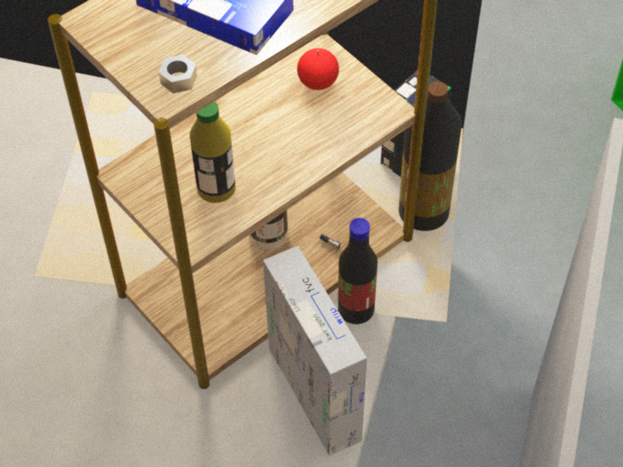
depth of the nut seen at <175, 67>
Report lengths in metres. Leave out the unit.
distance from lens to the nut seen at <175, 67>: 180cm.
1.8
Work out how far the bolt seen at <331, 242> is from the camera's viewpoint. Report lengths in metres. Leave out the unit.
2.54
